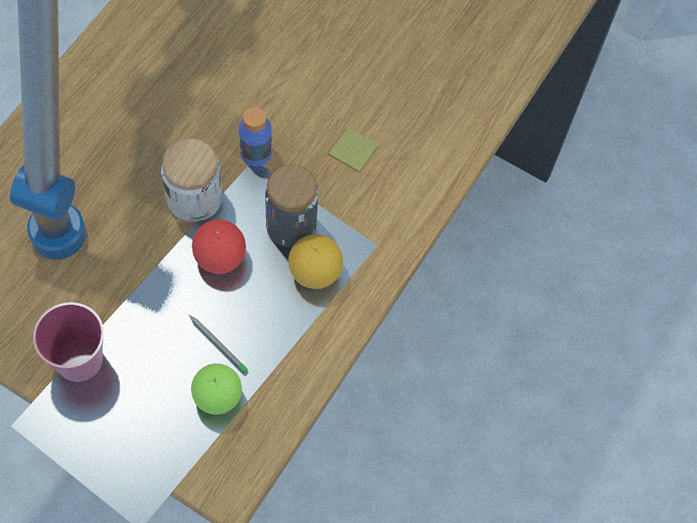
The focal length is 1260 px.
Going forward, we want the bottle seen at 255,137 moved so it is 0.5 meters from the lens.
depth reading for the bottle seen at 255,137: 1.7 meters.
